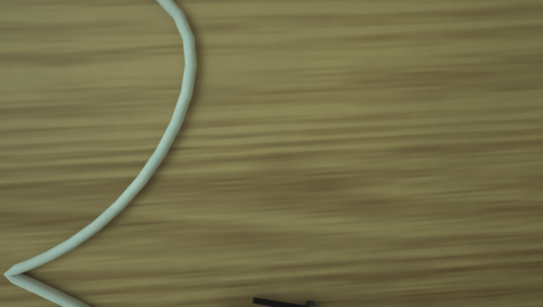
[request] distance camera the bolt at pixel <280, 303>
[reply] 12.9 centimeters
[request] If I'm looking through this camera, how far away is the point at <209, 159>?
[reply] 12 centimeters
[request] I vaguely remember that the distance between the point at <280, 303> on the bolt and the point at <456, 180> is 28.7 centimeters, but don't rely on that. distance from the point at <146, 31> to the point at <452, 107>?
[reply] 12.5 centimeters
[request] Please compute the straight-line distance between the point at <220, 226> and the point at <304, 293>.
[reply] 5 centimeters
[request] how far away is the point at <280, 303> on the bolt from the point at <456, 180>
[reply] 9.4 centimeters
